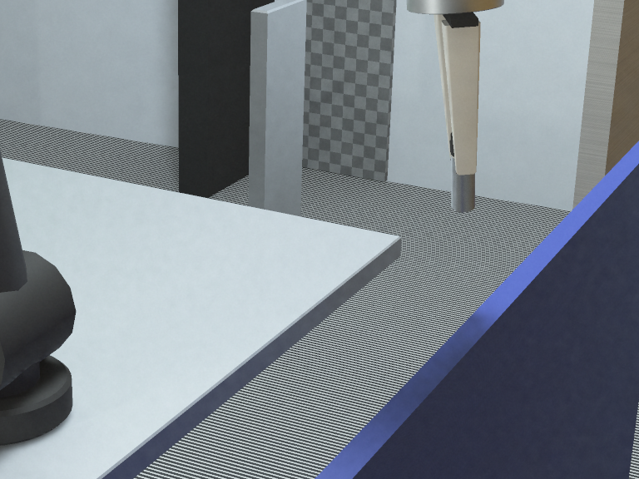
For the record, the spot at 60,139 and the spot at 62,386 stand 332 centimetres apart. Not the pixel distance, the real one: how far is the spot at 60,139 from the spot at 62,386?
332 centimetres, going by the figure you gave.
